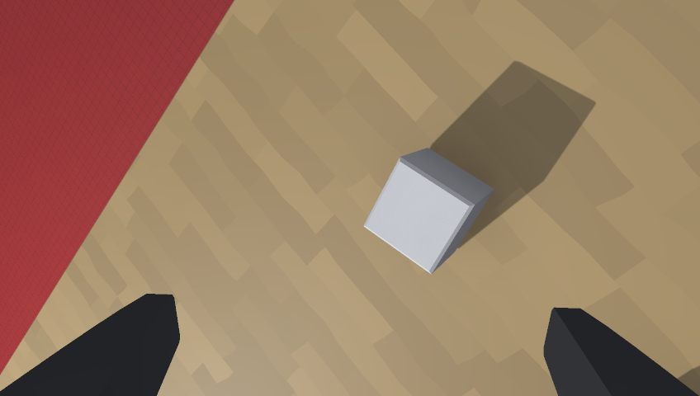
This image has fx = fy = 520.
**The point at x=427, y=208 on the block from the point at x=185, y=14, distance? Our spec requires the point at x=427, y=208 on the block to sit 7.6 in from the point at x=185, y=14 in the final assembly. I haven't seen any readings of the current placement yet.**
51.4 in

